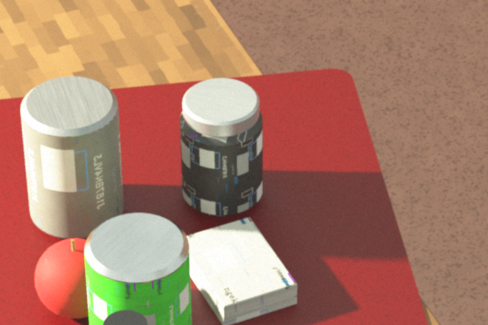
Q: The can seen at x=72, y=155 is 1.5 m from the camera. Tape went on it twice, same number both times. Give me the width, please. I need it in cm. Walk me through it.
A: Distance ≈ 150.0 cm (given)
Endpoints: (25, 160), (120, 155)
Apparent size = sqrt((120 - 25)^2 + (160 - 155)^2) = 95 px
Focal length ≈ 2210 px
Real size = distance * apparent size / focal length = 150.0 * 95 / 2210 = 6.4 cm
